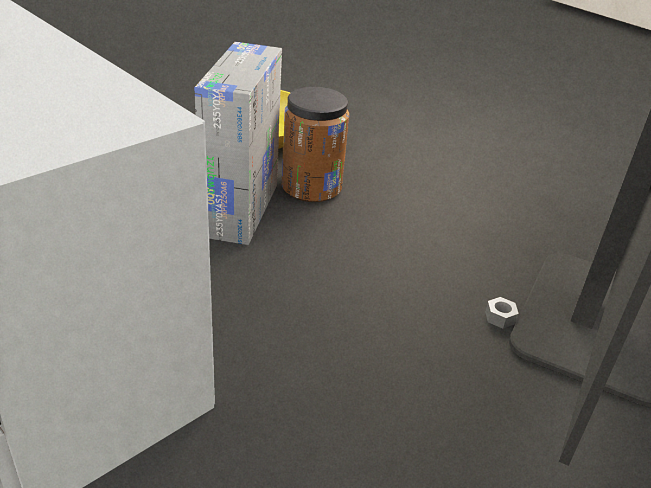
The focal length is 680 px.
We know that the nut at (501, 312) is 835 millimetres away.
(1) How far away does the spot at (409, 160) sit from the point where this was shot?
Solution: 1175 millimetres
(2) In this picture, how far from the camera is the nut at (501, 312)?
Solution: 835 millimetres
